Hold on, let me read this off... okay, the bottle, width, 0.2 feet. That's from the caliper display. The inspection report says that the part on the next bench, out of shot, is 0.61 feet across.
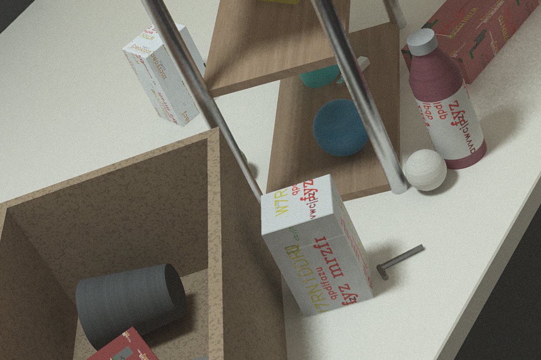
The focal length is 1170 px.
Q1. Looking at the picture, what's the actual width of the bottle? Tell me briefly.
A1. The stated value is 0.2 feet.

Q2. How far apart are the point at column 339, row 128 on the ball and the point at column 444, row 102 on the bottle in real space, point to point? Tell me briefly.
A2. 0.5 feet

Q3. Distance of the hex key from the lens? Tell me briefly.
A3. 4.4 feet.

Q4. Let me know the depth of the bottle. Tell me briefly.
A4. The camera is 4.5 feet from the bottle.

